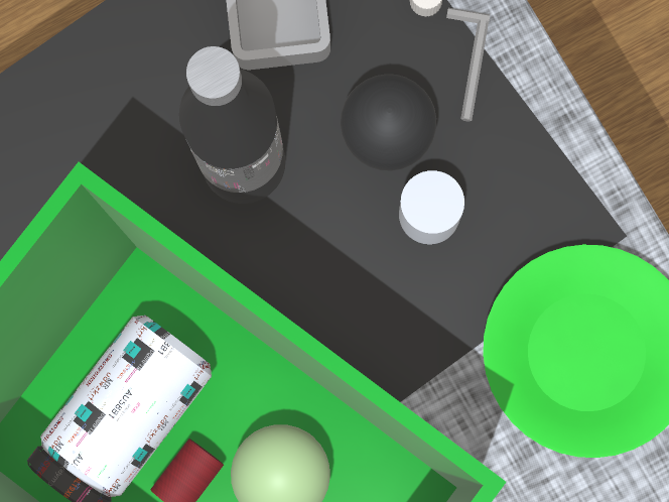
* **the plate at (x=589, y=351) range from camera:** 105 cm
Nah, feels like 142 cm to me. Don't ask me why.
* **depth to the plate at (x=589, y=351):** 105 cm
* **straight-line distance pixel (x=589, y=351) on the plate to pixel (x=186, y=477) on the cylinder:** 29 cm
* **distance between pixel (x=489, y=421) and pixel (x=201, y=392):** 20 cm
